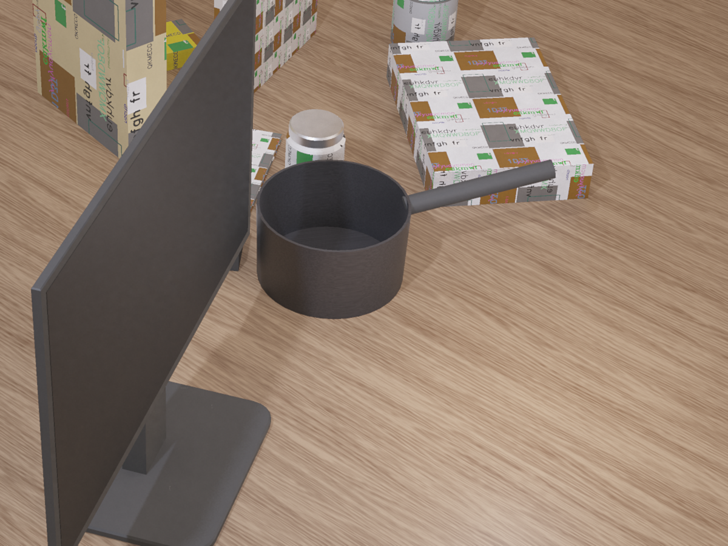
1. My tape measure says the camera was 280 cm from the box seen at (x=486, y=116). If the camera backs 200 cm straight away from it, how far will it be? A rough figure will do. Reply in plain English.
That would be 480 cm.
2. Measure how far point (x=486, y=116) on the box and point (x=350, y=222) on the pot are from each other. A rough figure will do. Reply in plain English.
Measured point to point, point (x=486, y=116) on the box and point (x=350, y=222) on the pot are 30 cm apart.
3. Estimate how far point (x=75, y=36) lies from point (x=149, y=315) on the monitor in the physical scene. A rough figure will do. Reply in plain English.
The 3D distance between point (x=149, y=315) on the monitor and point (x=75, y=36) comes to 80 cm.
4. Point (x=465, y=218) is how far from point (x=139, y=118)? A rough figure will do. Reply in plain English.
The segment joining point (x=139, y=118) and point (x=465, y=218) has a length of 50 cm.
